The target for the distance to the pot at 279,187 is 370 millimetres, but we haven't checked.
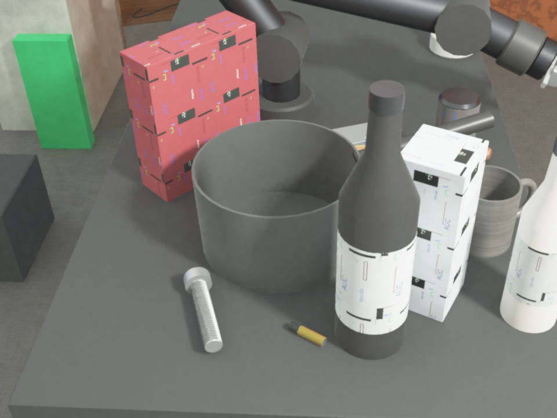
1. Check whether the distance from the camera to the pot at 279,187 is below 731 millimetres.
No
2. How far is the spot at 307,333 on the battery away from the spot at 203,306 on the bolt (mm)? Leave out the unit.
117
